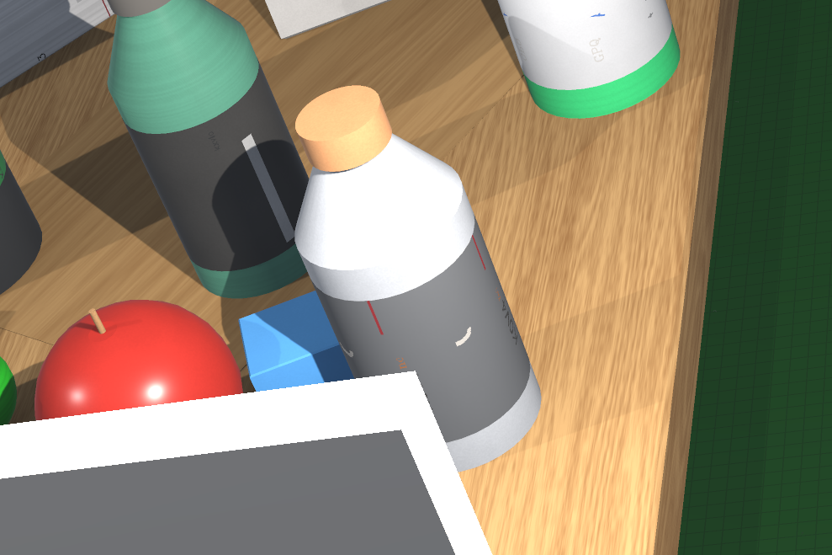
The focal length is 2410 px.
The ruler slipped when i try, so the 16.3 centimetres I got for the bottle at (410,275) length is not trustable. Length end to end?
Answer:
about 14.8 centimetres
